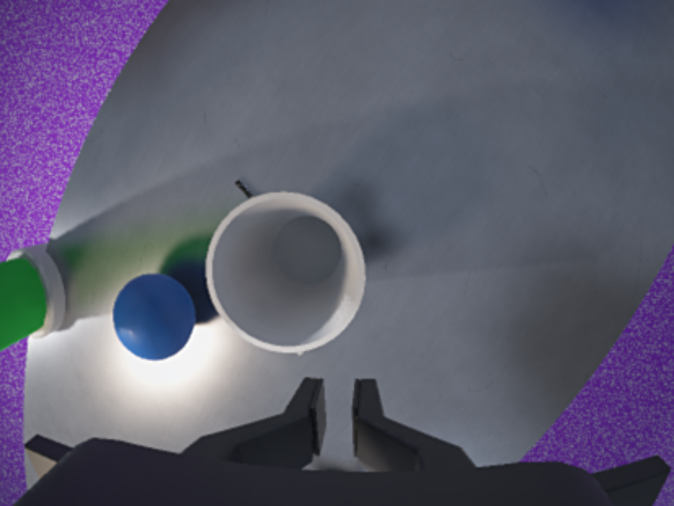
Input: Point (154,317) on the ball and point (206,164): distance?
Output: About 11.5 cm.
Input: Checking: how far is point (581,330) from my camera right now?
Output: It's 25 cm away.
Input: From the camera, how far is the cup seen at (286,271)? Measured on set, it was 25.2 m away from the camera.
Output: Roughly 25.2 cm. The 25.2 m figure must have the wrong number or unit.
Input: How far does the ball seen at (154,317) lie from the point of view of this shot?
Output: I'd estimate 20.7 cm.
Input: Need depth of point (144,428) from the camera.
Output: Maybe 28.8 cm.
